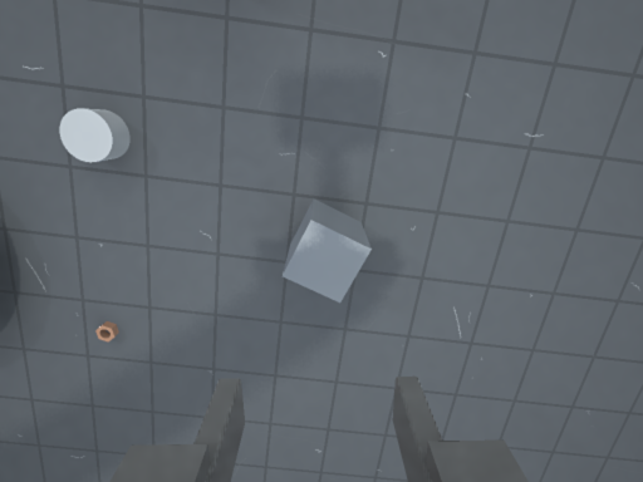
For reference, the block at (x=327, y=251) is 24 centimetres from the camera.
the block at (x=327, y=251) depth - 24 centimetres
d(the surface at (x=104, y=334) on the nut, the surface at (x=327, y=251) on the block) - 24.1 centimetres
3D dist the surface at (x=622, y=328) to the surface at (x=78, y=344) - 51.4 centimetres
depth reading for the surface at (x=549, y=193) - 29.6 centimetres
